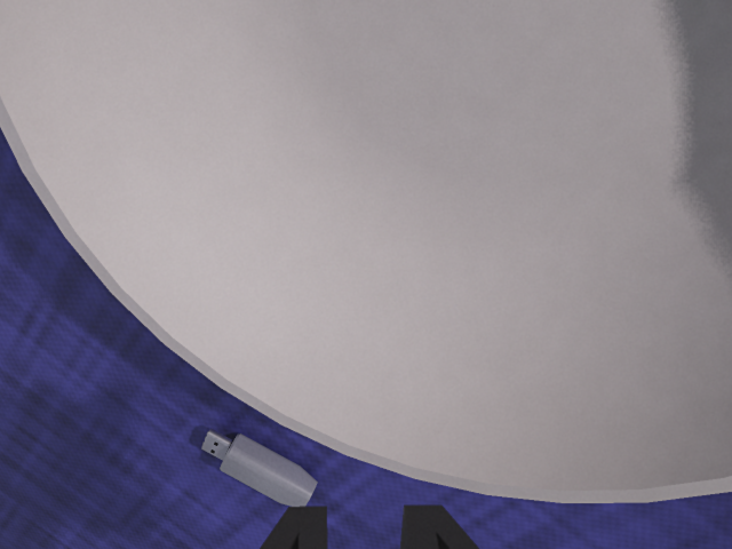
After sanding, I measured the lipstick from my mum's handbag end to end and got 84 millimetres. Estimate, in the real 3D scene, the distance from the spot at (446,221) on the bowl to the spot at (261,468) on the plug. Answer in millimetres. 92 millimetres
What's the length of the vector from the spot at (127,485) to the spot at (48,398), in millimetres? 37 millimetres
